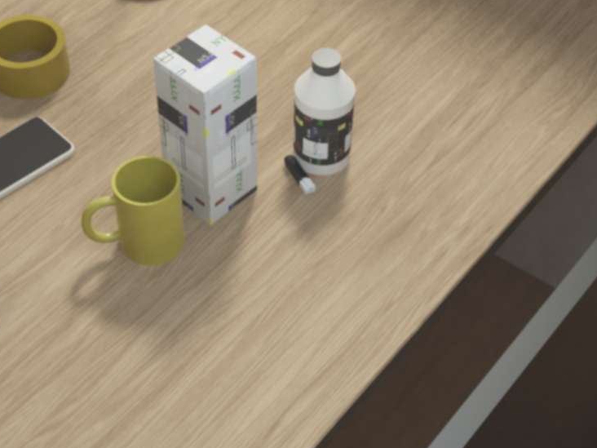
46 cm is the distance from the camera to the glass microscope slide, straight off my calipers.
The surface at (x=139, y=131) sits 139 cm from the camera.
